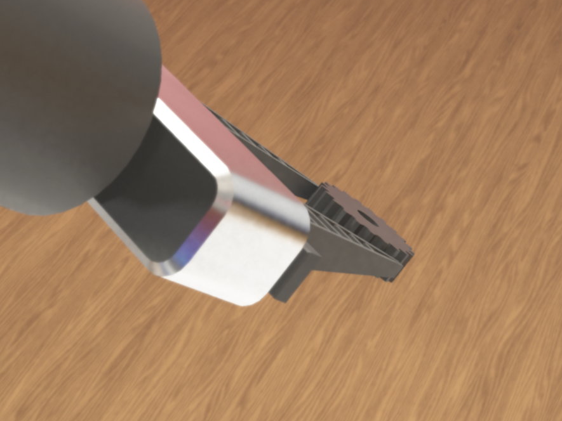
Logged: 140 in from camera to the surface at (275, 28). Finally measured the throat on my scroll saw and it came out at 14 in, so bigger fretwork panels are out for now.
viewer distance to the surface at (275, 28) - 140 in.
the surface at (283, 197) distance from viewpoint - 17.3 in.
